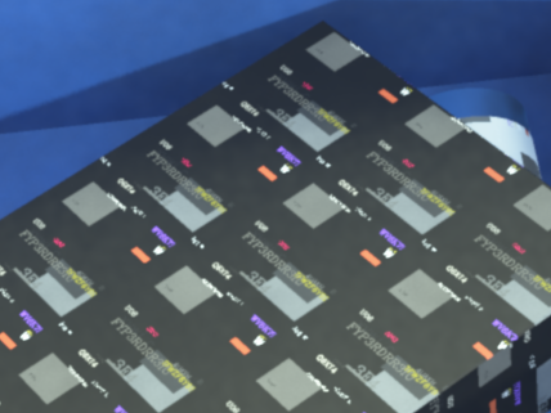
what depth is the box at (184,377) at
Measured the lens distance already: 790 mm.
790 mm

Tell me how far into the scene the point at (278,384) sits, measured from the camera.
783 mm

